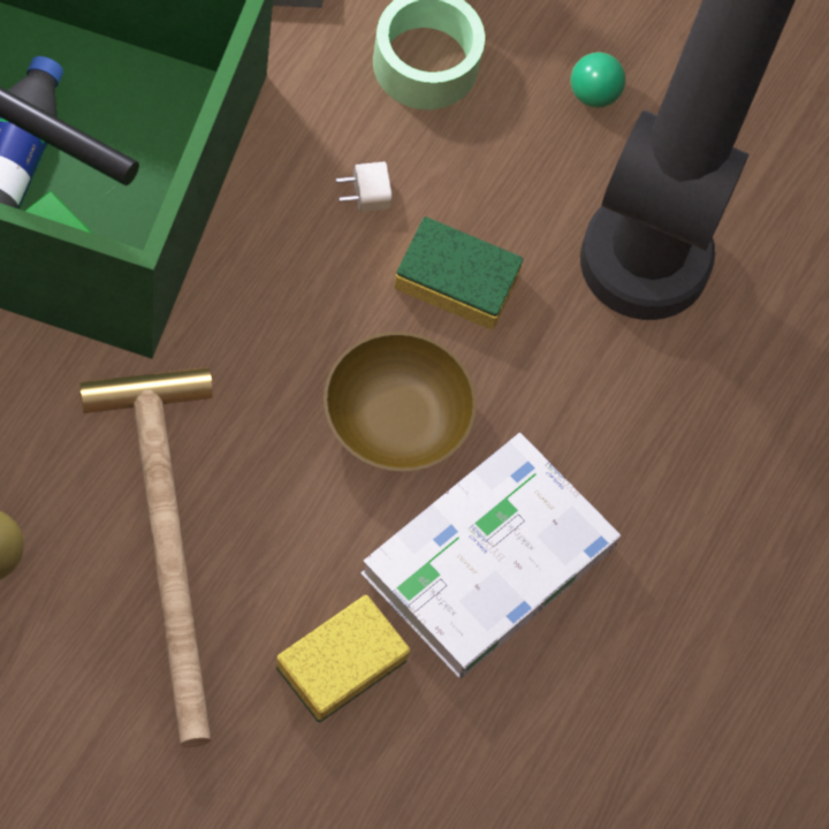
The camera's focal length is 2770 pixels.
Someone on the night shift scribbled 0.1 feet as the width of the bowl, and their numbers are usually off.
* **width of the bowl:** 0.4 feet
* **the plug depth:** 7.9 feet
